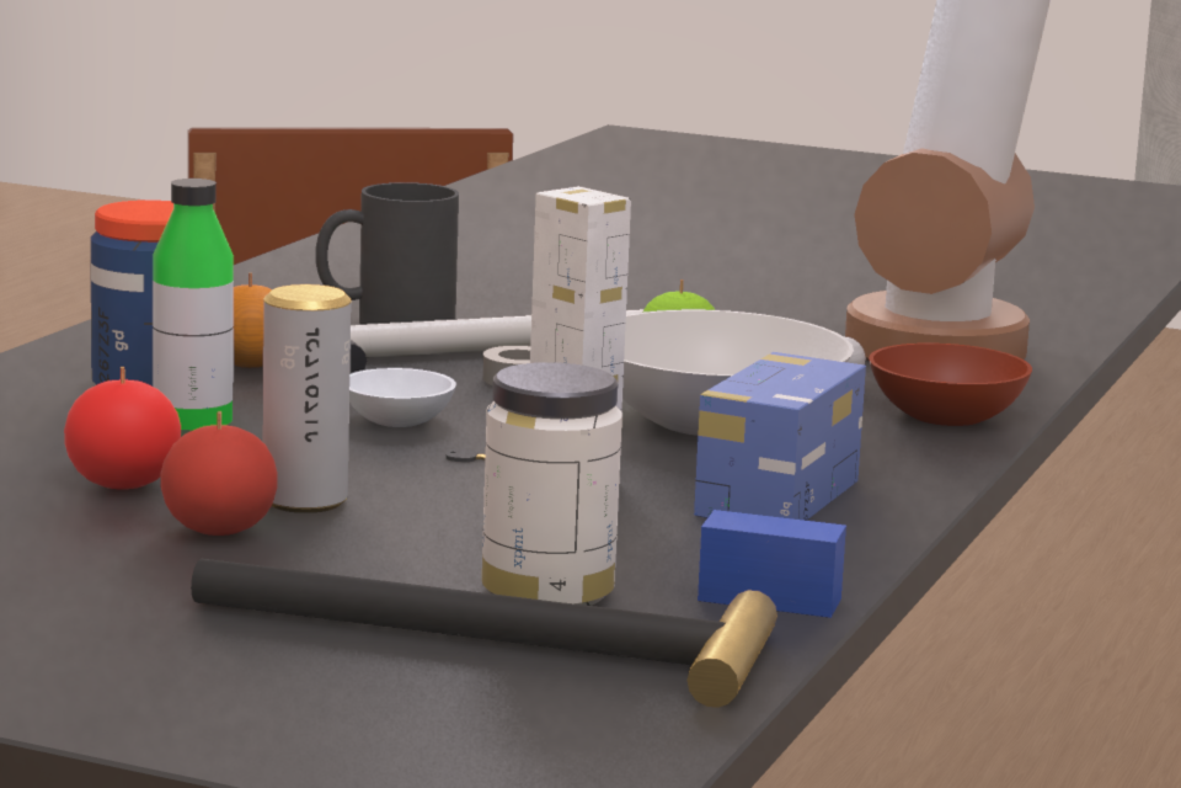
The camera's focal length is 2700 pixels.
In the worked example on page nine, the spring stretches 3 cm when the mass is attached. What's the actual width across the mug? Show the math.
Distance from the camera ≈ 211.4 cm
Edge pixels: (315, 253), (457, 253)
Span in the image = 457 - 315 = 142 px
True span = distance from the camera * span in the image / focal length = 211.4 * 142 / 2700 = 11.1 cm
